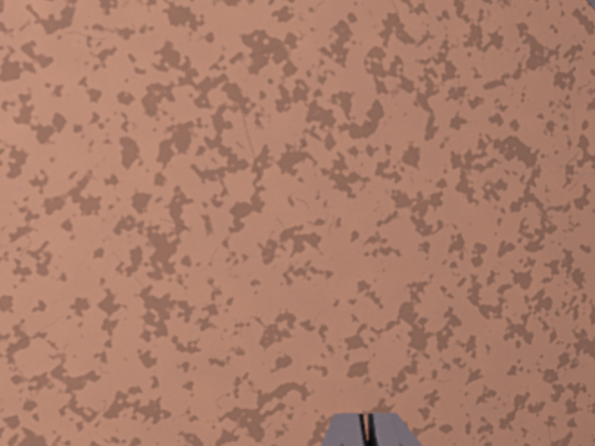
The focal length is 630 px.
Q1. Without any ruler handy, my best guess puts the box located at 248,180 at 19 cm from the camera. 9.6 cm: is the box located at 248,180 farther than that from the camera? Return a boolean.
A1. true

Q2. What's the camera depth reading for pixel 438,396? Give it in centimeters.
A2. 16.6

